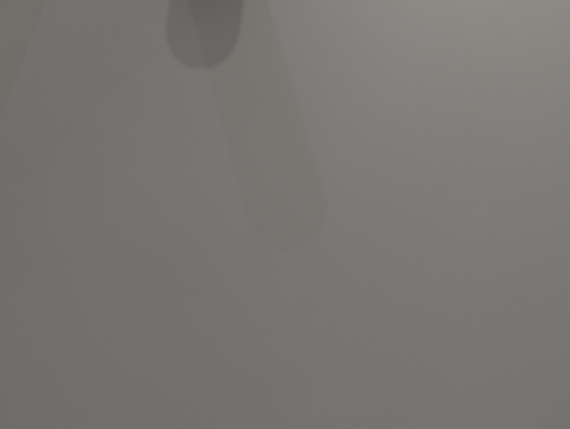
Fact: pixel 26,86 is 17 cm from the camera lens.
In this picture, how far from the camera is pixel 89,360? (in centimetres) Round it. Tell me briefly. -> That's 17 cm.
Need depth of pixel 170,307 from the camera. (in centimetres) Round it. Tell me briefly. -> The camera is 16 cm from pixel 170,307.
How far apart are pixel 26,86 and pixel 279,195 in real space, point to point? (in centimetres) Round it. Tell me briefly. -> It comes to 7 cm.
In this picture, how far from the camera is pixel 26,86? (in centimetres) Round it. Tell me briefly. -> According to the information above, 17 cm.
